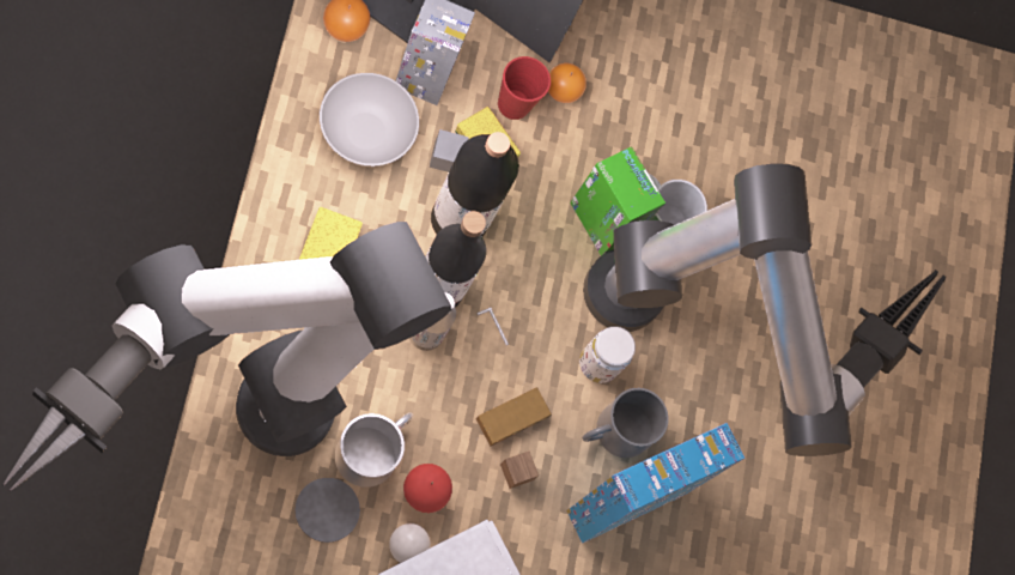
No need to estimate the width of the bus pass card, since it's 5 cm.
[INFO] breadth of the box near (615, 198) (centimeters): 10
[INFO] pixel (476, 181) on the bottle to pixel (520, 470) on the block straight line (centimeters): 42
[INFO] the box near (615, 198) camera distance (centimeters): 245
